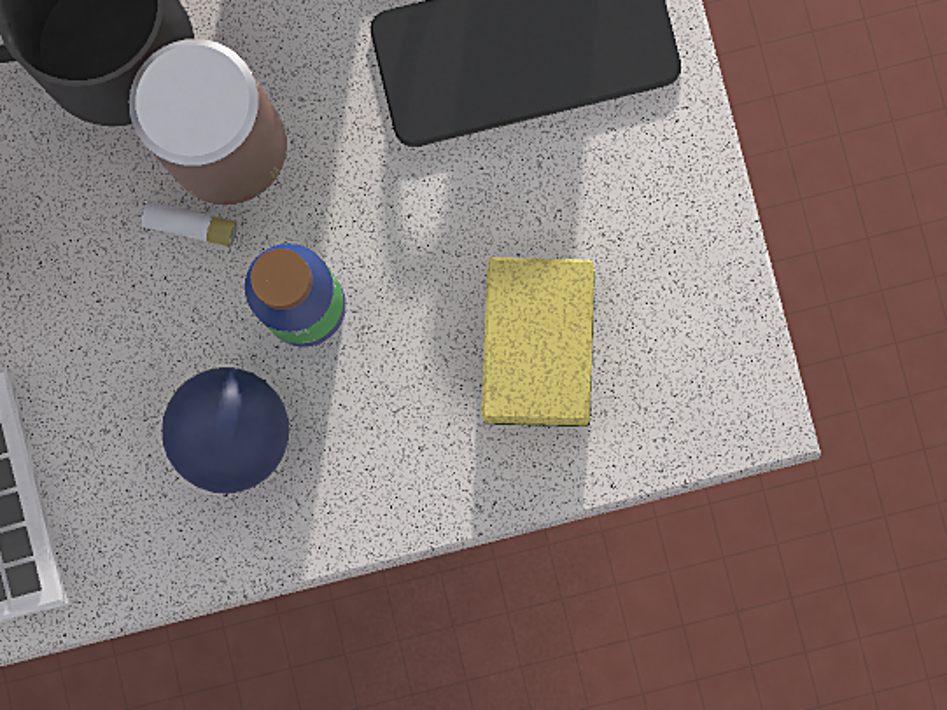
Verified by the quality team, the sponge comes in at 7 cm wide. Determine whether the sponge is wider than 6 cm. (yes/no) yes
